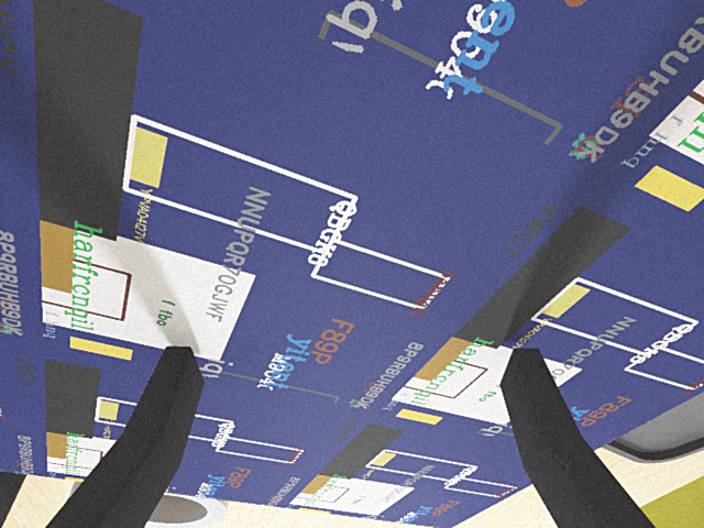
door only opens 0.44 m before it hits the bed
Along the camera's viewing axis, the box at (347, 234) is 0.09 m out.
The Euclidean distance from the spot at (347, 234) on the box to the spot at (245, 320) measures 0.04 m.
